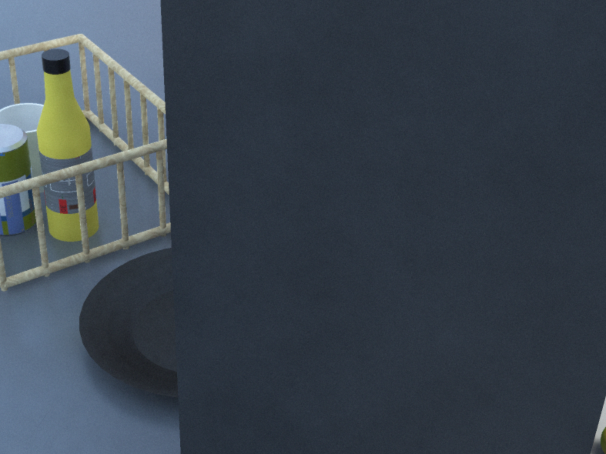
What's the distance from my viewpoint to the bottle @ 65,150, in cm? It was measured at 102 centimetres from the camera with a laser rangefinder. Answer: 102 centimetres
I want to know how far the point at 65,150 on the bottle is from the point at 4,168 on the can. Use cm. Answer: 6.8 centimetres
